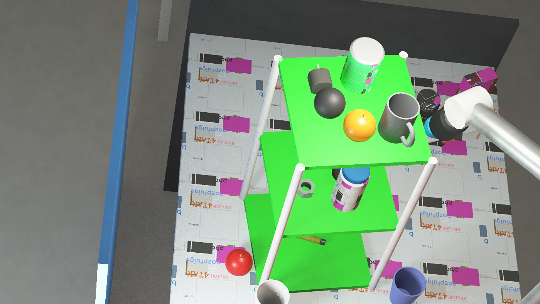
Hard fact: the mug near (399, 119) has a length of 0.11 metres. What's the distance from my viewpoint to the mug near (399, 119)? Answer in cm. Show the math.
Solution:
Physical size = 11.0 cm (from the question)
Endpoints: (393, 143), (406, 93)
Size in the image = sqrt((406 - 393)^2 + (143 - 93)^2) = 52 px
Focal length: about 1160 px
Distance from the camera = focal length * physical size / size in the image = 1160 * 11.0 / 52 = 245.4 cm
